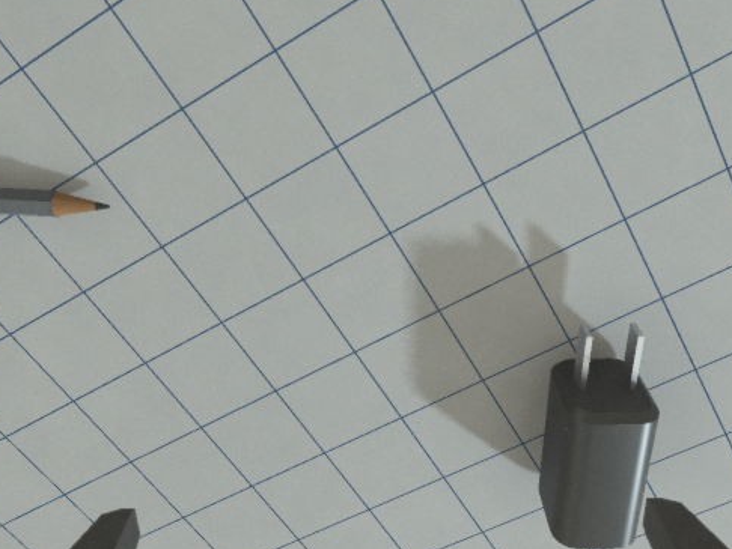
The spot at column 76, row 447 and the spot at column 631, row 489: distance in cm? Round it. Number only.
16
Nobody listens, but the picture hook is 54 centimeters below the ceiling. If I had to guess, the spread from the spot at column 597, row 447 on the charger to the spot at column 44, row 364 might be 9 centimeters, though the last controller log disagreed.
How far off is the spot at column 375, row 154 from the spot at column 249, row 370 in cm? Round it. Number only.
7
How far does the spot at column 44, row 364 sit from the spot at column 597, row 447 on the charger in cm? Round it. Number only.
15
